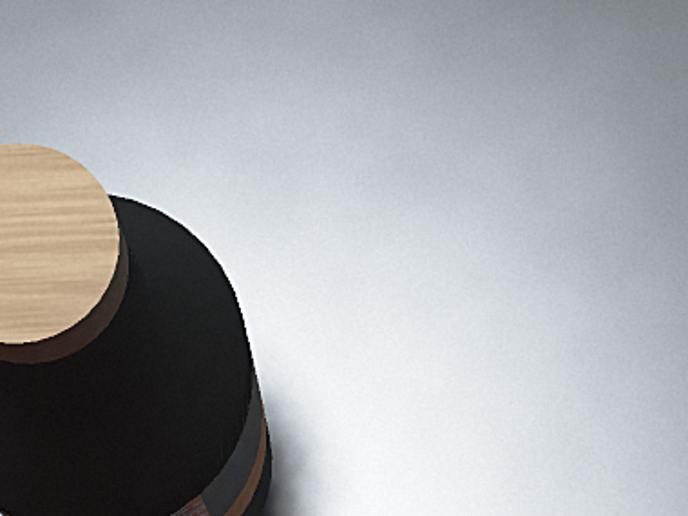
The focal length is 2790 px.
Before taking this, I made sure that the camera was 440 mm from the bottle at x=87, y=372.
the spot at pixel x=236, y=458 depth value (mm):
529
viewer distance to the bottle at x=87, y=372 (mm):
440
